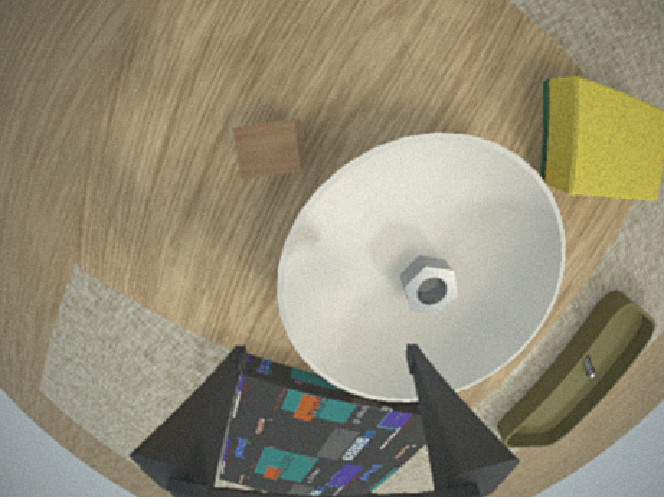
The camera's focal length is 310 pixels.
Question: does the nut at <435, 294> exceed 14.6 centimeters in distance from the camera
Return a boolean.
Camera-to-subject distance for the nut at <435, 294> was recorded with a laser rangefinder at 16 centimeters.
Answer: True

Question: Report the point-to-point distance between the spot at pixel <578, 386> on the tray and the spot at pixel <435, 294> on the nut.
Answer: Roughly 22.5 centimeters

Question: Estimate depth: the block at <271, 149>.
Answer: Roughly 11.3 centimeters

